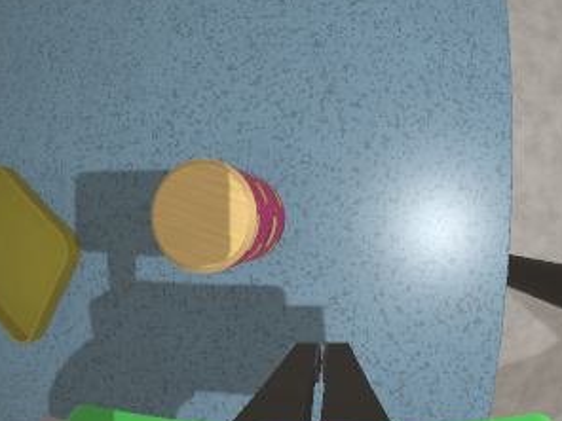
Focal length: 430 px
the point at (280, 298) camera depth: 14.6 inches.
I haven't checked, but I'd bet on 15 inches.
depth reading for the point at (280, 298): 14.6 inches.
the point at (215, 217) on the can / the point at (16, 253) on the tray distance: 12.1 inches.
